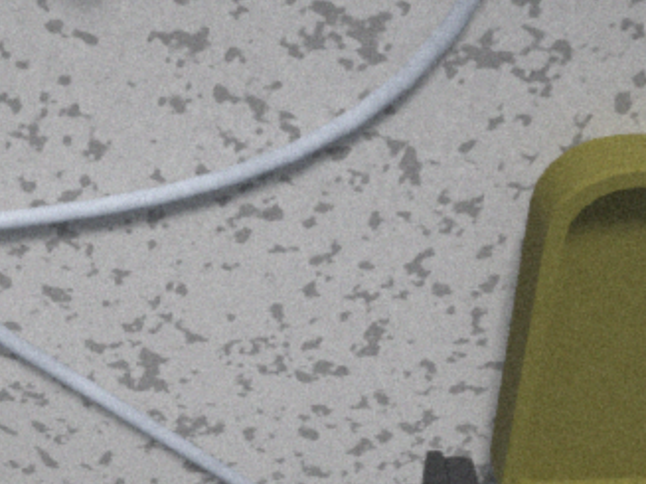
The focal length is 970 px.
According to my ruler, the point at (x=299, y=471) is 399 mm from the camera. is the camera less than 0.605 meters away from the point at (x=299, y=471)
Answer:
Yes
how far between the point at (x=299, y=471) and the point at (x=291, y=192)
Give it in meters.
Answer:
0.142 meters
